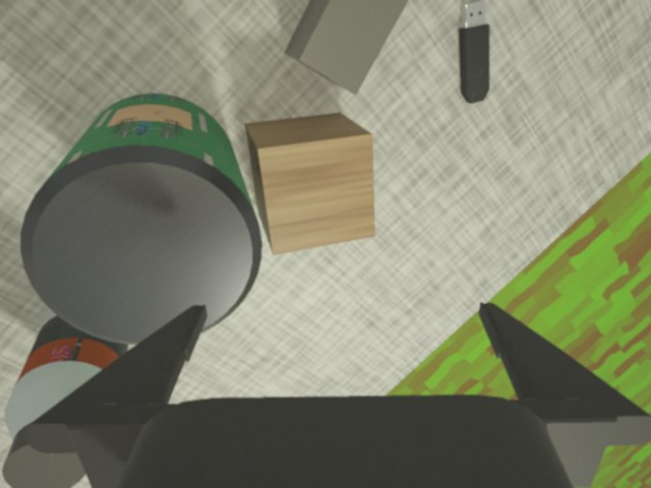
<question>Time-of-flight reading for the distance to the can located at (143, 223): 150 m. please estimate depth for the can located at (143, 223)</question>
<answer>I think there's been a mix-up: it looks like 150mm, not 150 m.</answer>
